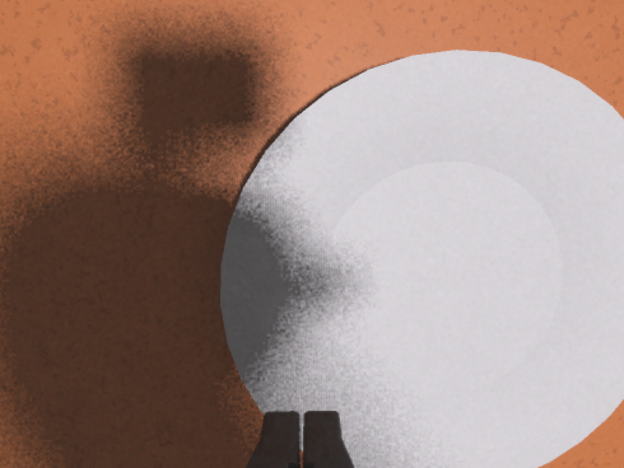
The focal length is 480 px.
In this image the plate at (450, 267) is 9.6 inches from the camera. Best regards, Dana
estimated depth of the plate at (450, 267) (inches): 9.6
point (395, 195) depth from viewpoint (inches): 9.3
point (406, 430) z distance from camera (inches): 9.9
